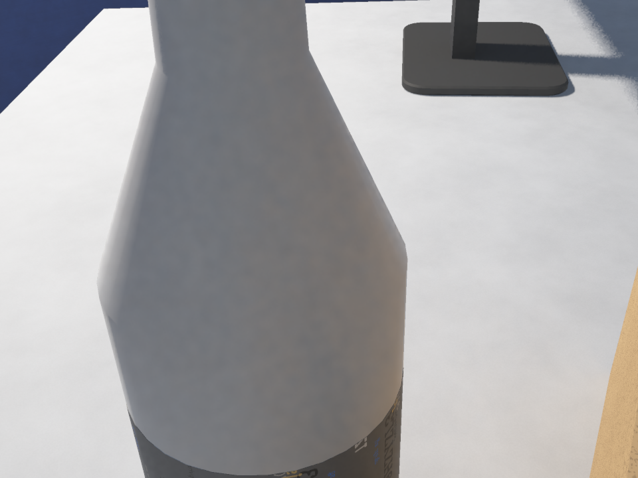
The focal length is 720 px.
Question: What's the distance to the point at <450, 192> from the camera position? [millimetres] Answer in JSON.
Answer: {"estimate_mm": 571}

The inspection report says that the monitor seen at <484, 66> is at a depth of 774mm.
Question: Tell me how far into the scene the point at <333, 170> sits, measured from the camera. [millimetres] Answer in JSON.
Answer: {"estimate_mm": 149}

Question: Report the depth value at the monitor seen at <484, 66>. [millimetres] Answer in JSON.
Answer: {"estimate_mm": 774}

